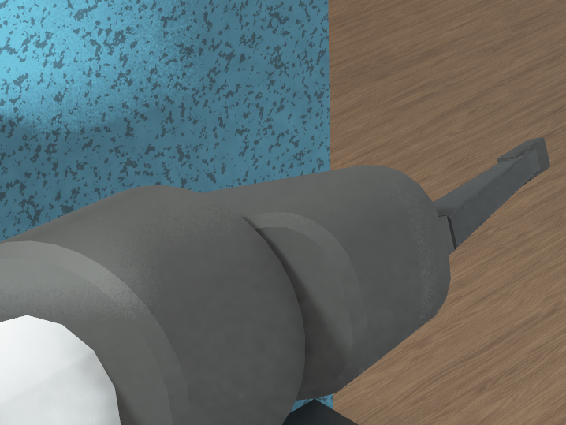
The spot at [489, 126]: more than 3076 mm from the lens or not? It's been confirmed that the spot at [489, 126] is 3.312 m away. Yes
